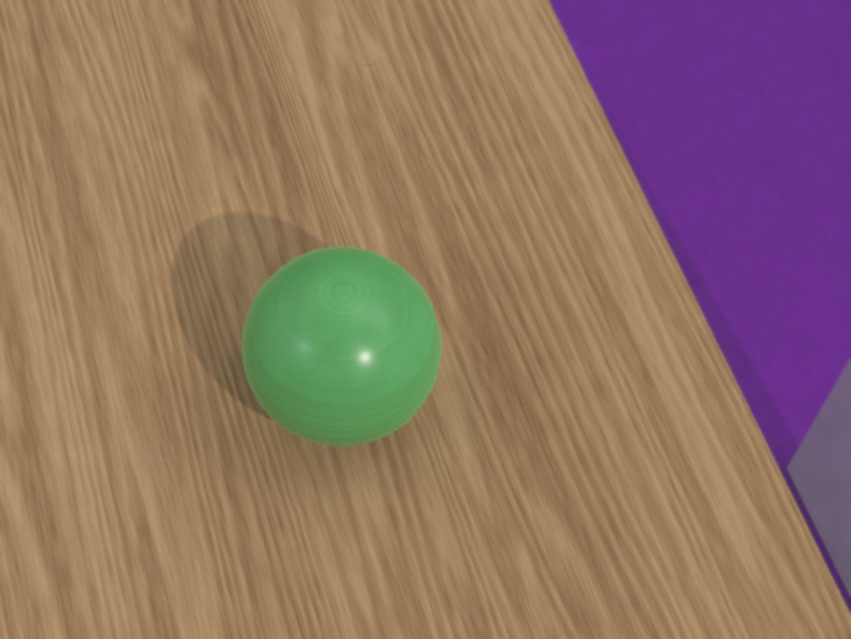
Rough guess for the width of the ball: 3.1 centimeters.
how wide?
about 5.5 centimeters
